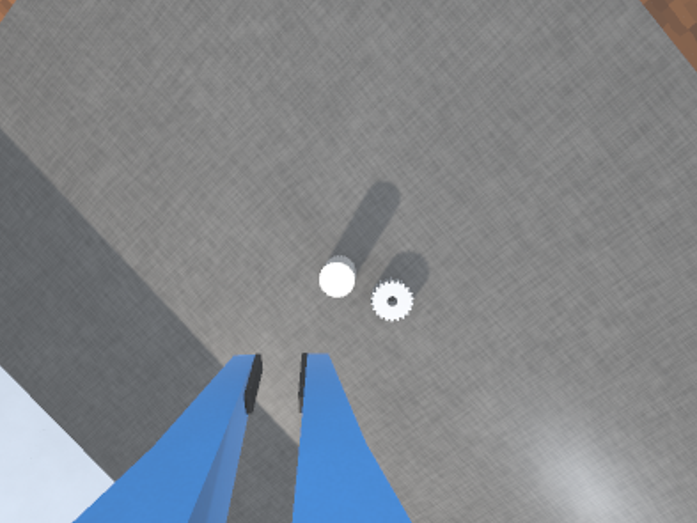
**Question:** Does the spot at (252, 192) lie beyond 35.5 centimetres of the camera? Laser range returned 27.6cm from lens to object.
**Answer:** No.

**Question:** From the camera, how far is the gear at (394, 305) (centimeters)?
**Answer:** 27.5

